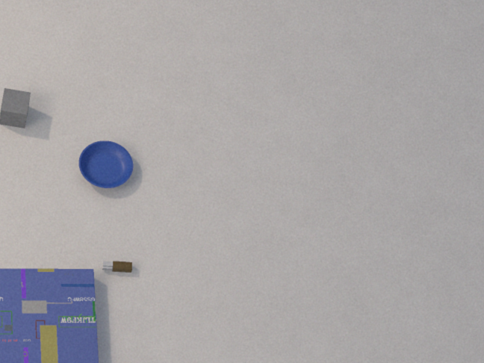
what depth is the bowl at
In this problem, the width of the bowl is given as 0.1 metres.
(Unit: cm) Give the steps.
Physical span ≈ 10.0 cm (as stated)
Opposite edges: (78, 164), (132, 164)
Span in pixels = 132 - 78 = 54 px
Focal length ≈ 1940 px
Depth = focal length * physical span / span in pixels = 1940 * 10.0 / 54 = 359.3 cm
